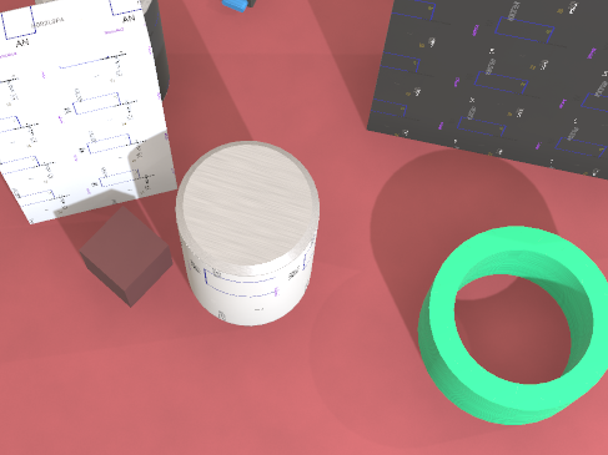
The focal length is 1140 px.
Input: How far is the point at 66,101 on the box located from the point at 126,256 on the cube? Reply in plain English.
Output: As the crow flies, the point at 66,101 on the box to the point at 126,256 on the cube is 123 mm.
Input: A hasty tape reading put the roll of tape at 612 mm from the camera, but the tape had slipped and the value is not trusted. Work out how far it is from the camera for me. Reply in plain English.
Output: The z-distance from the camera to the roll of tape is 654 mm.
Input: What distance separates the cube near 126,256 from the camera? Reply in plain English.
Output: The range from the camera to the cube near 126,256 is 649 mm.
